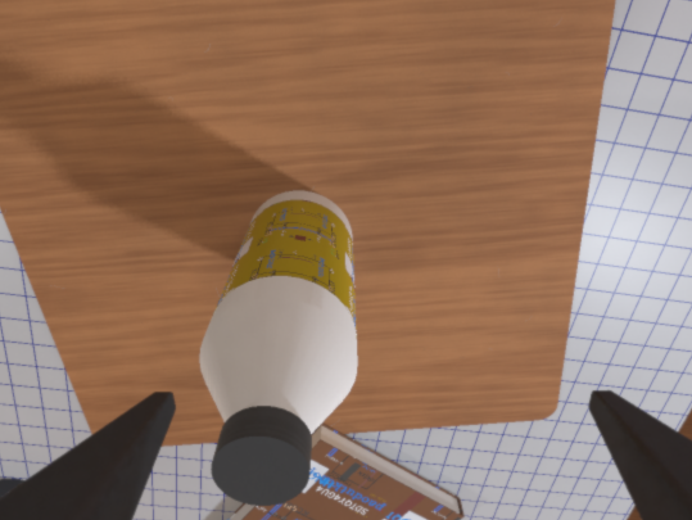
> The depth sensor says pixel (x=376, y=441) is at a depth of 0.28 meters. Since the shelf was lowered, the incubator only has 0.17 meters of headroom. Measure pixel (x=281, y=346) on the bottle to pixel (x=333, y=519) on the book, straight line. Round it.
0.2 meters
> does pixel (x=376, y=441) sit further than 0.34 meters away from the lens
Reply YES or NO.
NO
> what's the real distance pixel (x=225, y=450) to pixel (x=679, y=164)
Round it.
0.21 meters
